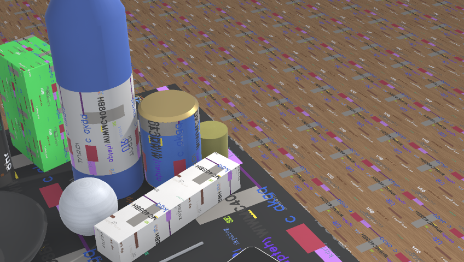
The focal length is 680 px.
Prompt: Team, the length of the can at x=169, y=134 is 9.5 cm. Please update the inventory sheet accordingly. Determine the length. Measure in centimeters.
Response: 9.5

